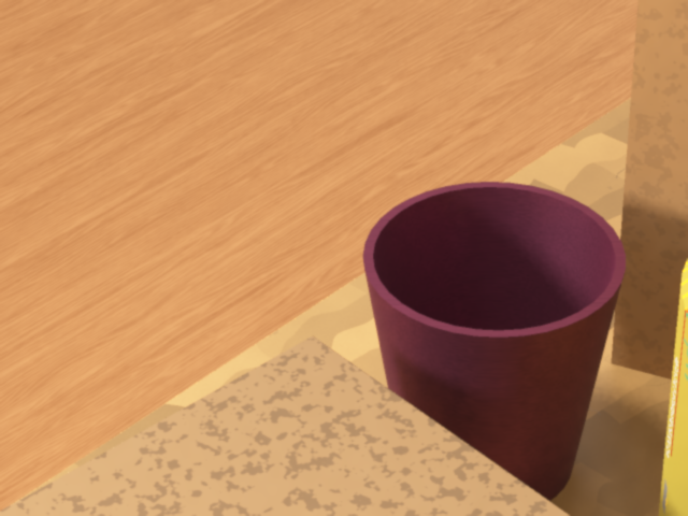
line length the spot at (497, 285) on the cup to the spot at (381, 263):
50 millimetres.
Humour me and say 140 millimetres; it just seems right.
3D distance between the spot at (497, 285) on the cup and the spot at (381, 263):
50 millimetres.
